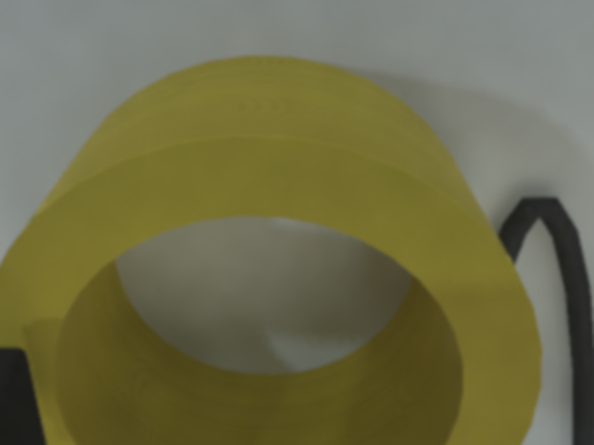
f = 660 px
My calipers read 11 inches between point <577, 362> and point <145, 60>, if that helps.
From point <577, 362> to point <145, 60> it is 11 inches.
